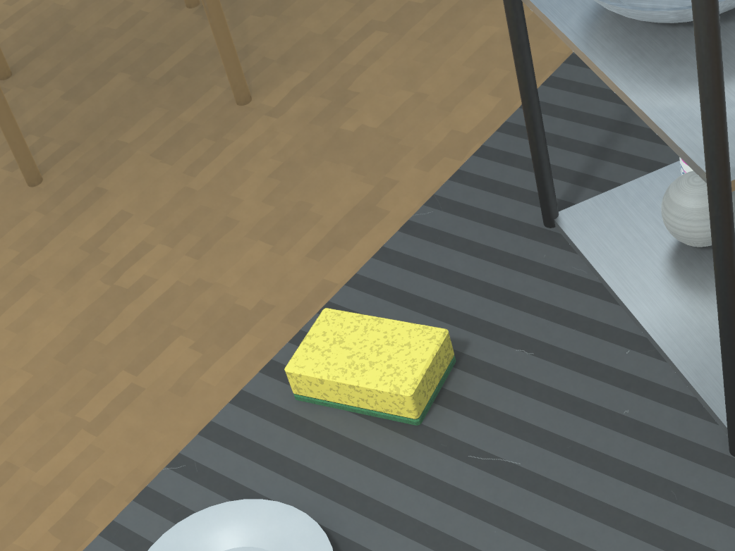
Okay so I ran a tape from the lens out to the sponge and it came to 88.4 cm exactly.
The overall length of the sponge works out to 9.3 cm.
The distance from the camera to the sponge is 88.4 cm.
